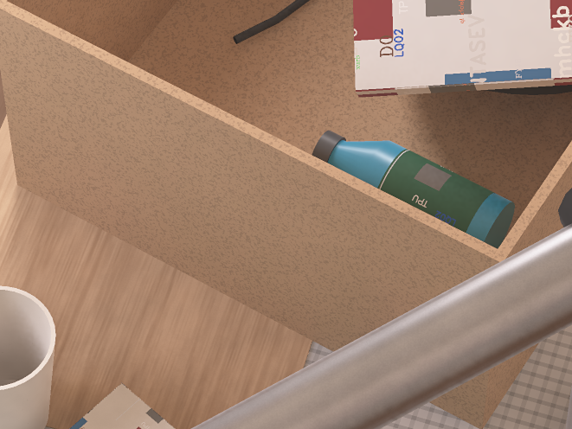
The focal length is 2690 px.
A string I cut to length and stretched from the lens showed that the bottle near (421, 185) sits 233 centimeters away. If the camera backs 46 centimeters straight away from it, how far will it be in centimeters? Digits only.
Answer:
279
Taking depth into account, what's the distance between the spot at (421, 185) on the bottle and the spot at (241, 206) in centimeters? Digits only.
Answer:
19
